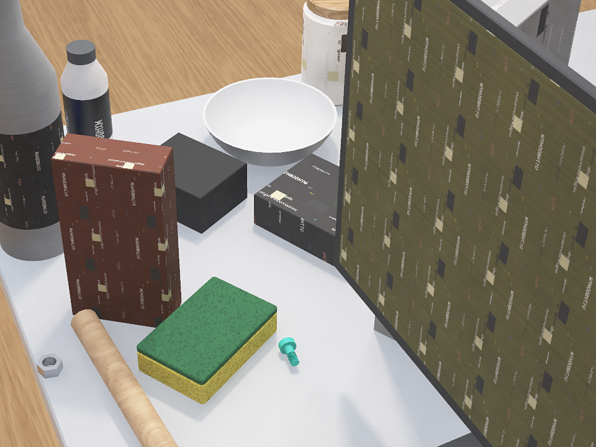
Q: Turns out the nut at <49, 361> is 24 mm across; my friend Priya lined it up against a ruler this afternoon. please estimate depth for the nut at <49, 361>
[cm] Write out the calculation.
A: Actual size: about 2.4 cm, as given
Opposite edges: (37, 367), (62, 363)
Size in pixels = sqrt((62 - 37)^2 + (367 - 363)^2) = 25 px
Focal length: about 1130 px
Distance from the camera = focal length * actual size / size in pixels = 1130 * 2.4 / 25 = 108.5 cm
